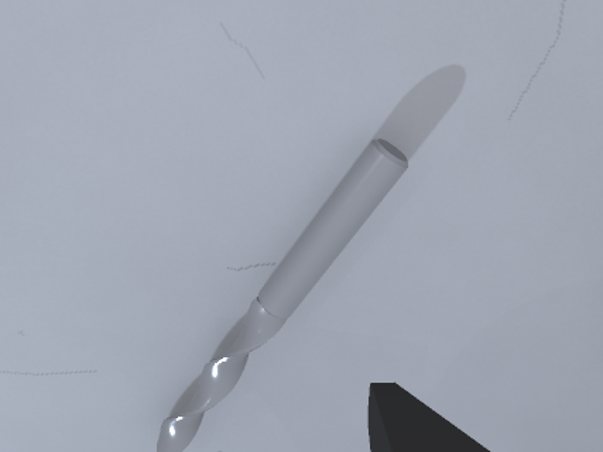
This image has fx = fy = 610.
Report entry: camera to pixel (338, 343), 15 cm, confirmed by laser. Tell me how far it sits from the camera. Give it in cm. 15 cm
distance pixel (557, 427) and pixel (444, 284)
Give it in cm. roughly 6.2 cm
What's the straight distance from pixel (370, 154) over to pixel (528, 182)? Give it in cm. roughly 3.7 cm
